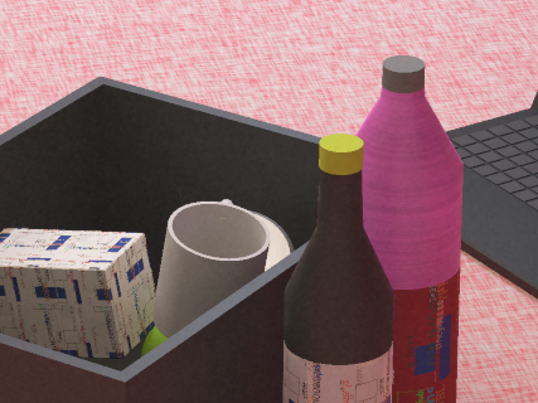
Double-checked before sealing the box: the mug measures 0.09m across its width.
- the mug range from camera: 3.01m.
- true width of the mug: 0.09m.
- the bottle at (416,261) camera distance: 2.98m.
